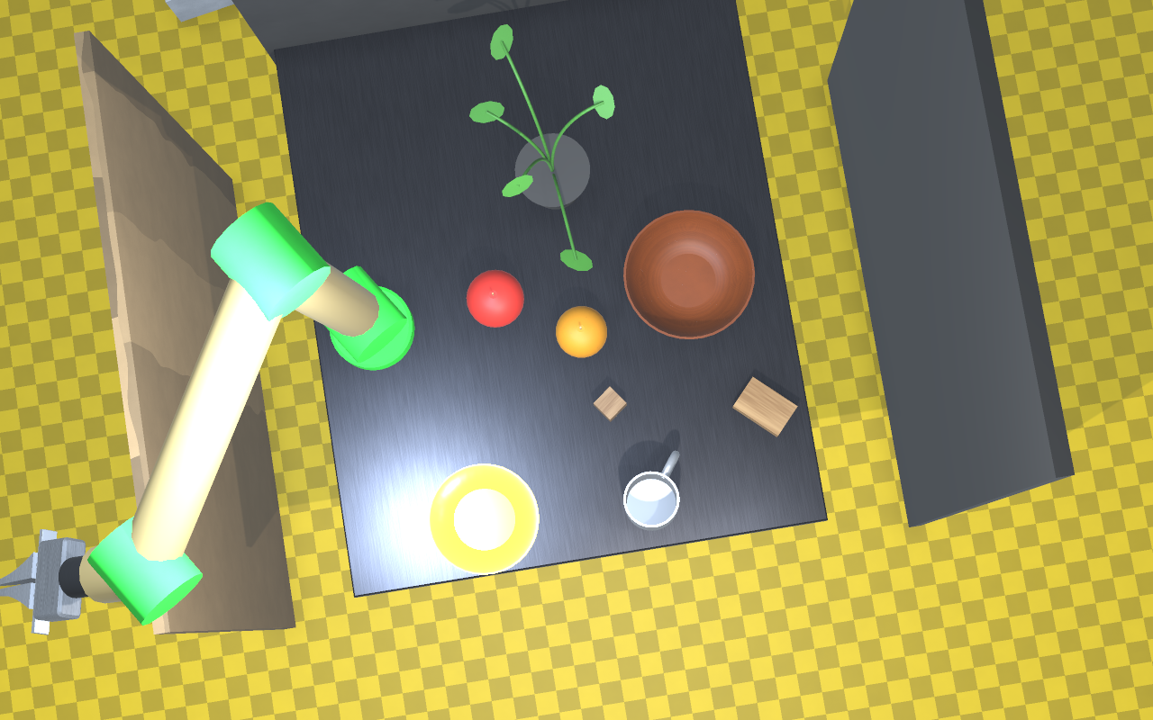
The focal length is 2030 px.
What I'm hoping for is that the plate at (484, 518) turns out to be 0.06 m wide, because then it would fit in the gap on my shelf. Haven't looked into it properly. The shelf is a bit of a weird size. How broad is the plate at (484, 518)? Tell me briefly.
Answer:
About 0.14 m across.
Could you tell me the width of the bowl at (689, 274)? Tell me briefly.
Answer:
roughly 0.17 m
